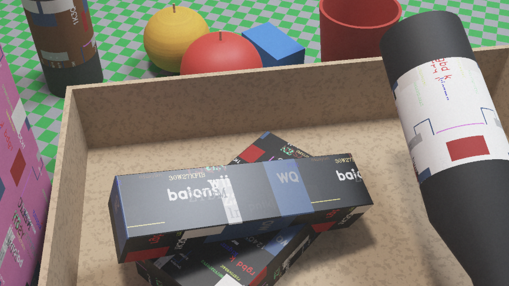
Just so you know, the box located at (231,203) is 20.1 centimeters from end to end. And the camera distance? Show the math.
Actual size ≈ 20.1 cm (as stated)
Opposite edges: (110, 220), (363, 180)
Apparent size = √((363 − 110)² + (220 − 180)²) = 256 px
Focal length ≈ 530 px
Depth = focal length × actual size ÷ apparent size = 530 × 20.1 ÷ 256 = 41.6 cm
